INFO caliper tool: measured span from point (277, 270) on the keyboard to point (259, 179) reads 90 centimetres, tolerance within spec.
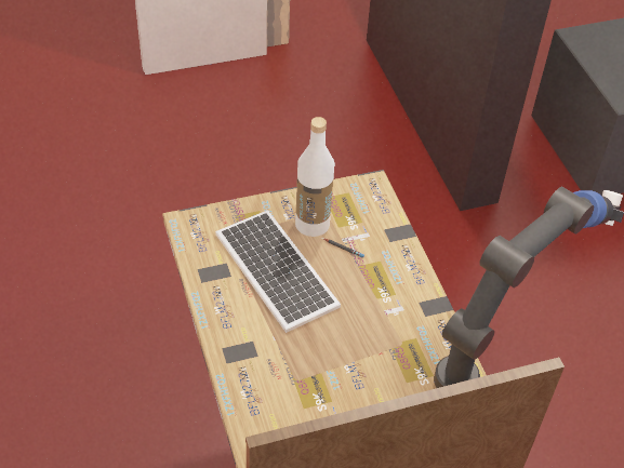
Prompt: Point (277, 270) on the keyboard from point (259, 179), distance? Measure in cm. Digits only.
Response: 90

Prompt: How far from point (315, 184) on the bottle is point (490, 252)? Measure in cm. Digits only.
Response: 34

